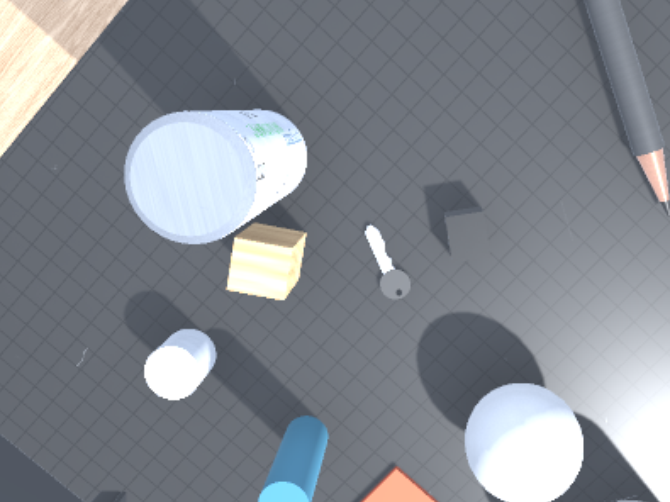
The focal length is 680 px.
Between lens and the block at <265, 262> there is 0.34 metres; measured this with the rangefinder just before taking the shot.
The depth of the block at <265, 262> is 0.34 metres.
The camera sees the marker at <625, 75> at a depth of 0.33 metres.
